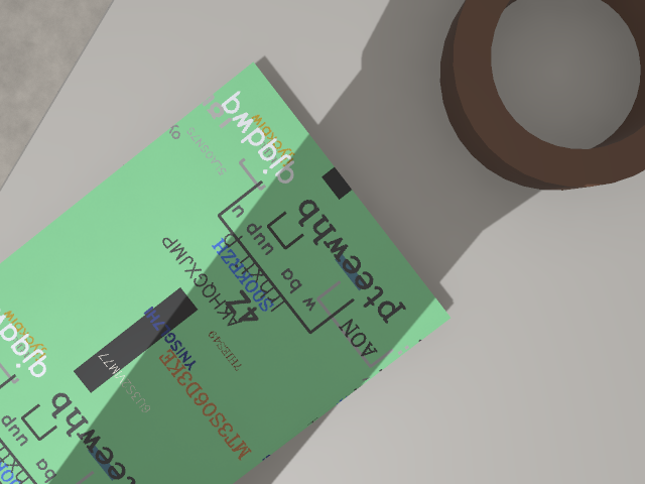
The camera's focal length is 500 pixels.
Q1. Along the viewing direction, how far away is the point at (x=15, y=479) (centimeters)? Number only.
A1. 22.6

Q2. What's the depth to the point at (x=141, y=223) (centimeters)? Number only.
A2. 22.1

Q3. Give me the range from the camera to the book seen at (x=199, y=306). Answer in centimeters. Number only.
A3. 22.2

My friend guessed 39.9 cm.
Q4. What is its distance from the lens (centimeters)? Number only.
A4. 22.2

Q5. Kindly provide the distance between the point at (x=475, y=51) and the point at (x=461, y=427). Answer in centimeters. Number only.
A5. 16.8

